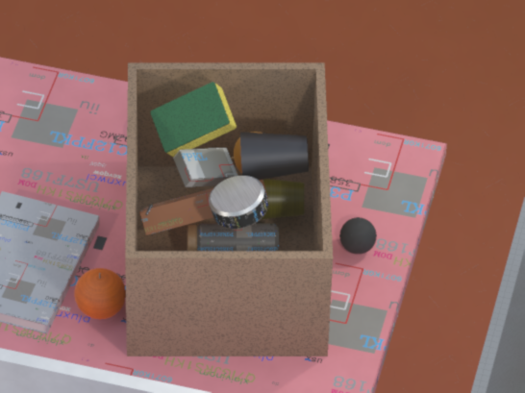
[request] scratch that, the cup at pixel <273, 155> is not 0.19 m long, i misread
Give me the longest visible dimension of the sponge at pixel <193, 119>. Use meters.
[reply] 0.11 m.
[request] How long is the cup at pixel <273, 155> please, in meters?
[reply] 0.1 m.
